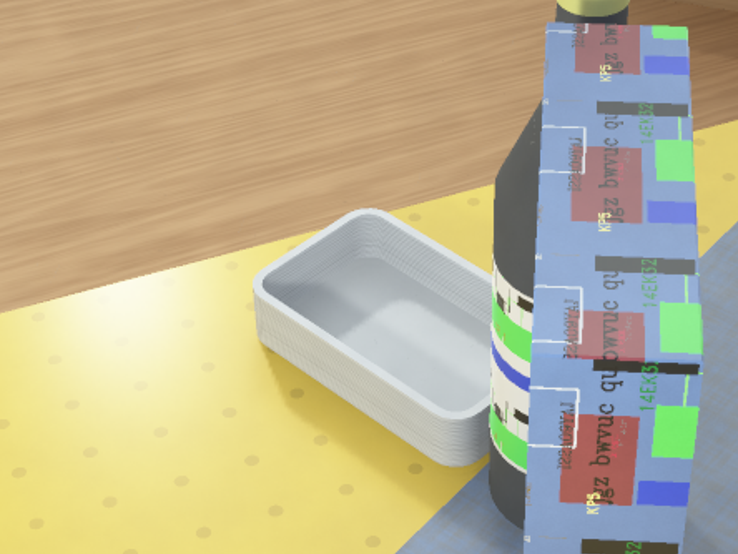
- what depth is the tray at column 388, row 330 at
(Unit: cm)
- 105.3 centimeters.
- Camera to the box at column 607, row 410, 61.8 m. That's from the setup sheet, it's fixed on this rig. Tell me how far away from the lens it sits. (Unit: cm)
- Roughly 61.8 centimeters. The 61.8 m figure must have the wrong number or unit.
